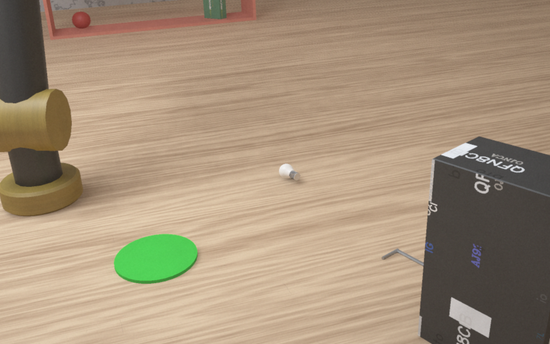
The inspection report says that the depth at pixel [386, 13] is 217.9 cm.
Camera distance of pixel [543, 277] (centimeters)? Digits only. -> 38.2
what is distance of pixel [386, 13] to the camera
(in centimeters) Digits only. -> 217.9
